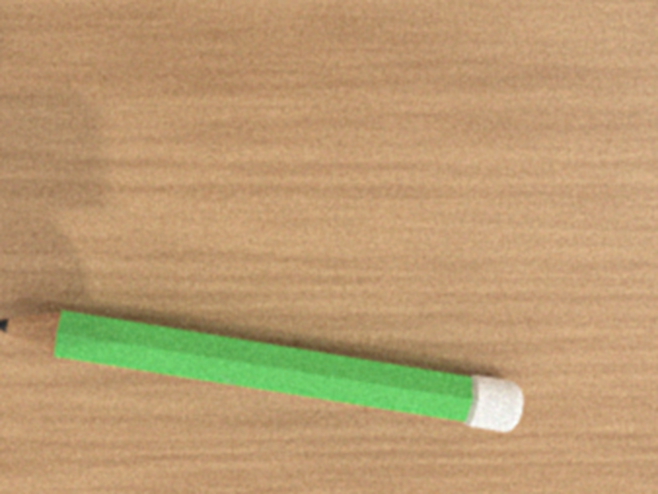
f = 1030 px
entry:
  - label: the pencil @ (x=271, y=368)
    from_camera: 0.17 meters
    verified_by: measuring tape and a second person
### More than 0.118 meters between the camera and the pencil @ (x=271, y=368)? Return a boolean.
true

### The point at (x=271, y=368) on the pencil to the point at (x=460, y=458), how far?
approx. 0.043 meters

